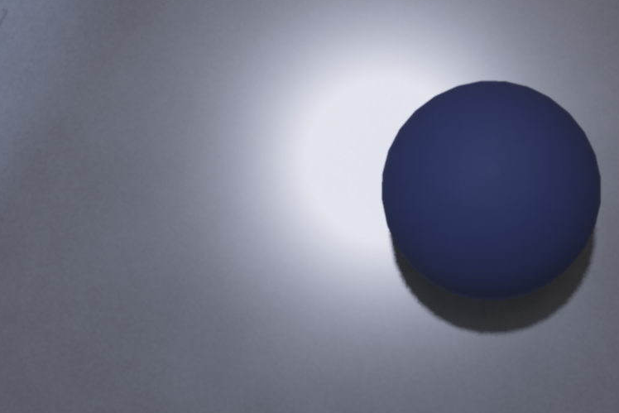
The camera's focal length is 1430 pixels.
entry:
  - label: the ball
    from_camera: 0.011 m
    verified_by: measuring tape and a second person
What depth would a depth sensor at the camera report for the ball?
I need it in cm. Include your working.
0.011 m can't be right, so I'll go by the picture.
True span ≈ 3.8 cm
Endpoints: (381, 190), (600, 190)
Apparent span = 600 − 381 = 219 px
Depth = focal length × true span / apparent span = 1430 × 3.8 / 219 = 24.8 cm
